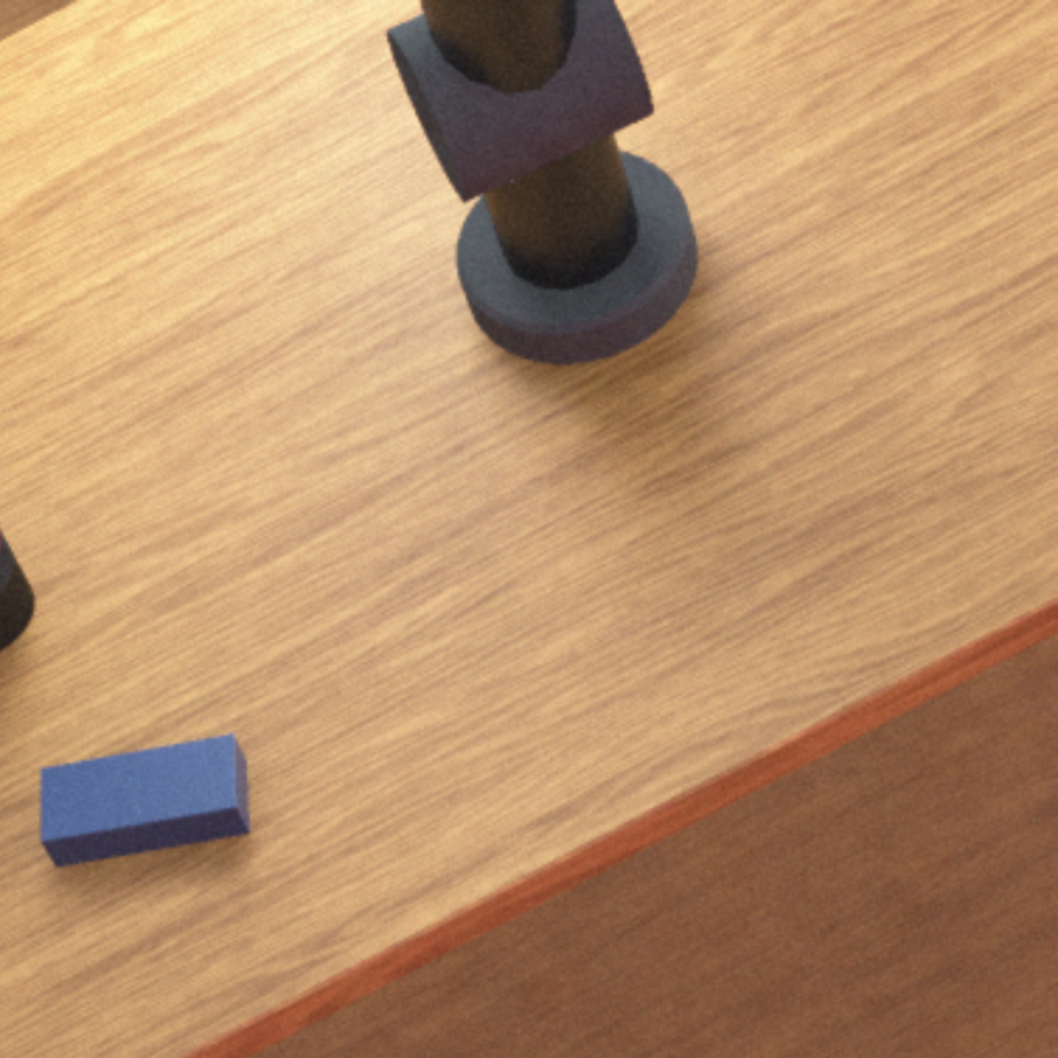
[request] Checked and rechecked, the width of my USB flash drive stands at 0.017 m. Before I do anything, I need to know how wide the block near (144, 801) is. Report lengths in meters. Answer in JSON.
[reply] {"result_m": 0.05}
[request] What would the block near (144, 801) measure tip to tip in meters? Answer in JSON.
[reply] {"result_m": 0.11}
